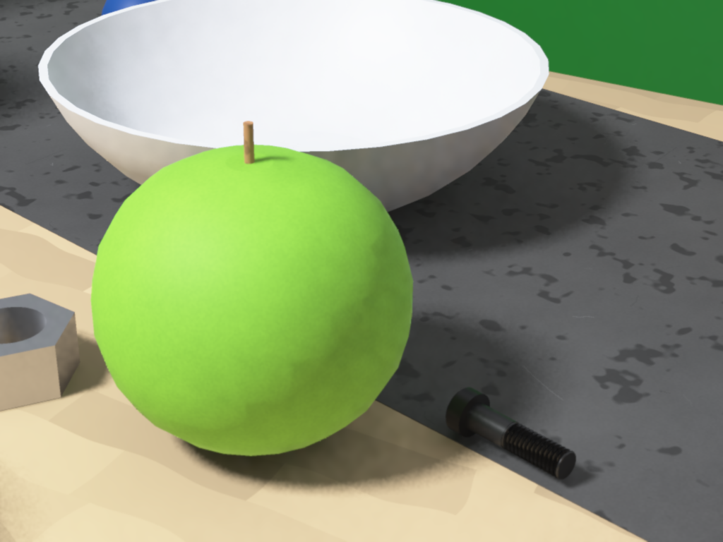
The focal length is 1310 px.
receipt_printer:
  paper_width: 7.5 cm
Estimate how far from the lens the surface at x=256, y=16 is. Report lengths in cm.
54.9 cm.
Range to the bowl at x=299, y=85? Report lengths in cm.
54.4 cm.
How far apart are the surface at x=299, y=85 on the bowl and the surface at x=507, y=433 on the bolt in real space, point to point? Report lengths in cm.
25 cm.
